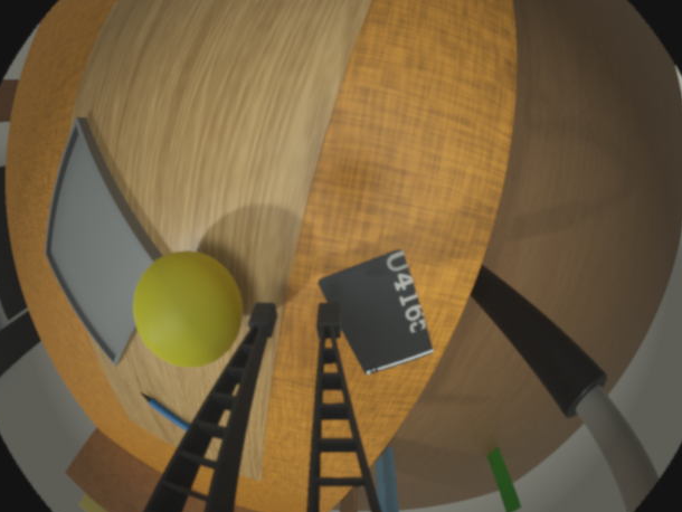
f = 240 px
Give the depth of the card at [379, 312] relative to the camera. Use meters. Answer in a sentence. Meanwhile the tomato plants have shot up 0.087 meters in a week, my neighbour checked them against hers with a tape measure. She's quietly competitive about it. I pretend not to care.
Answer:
Along the camera's viewing axis, the card at [379, 312] is 0.147 meters out.
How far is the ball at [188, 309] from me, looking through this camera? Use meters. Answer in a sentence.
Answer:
In camera coordinates, the ball at [188, 309] has a depth of 0.089 meters.
